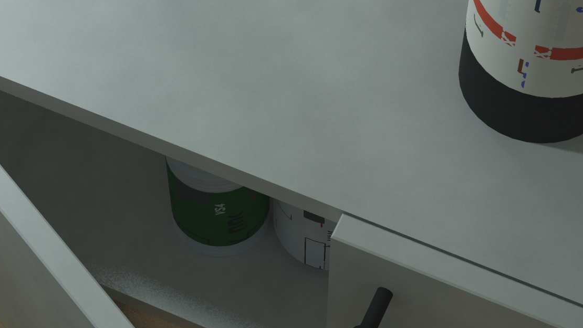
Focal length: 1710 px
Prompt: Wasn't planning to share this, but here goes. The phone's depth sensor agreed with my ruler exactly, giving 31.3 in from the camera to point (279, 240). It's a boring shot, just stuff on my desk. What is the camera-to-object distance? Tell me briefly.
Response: According to the information above, 31.3 in.

